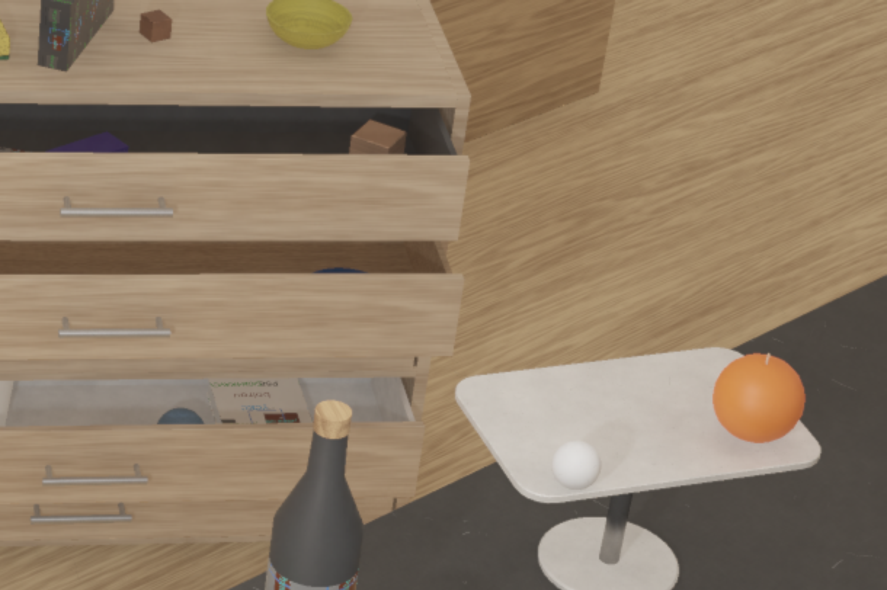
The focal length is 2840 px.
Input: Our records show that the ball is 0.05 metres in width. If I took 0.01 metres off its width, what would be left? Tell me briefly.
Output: That would be 0.04 metres.
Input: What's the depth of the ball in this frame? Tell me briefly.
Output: It's 2.96 metres away.
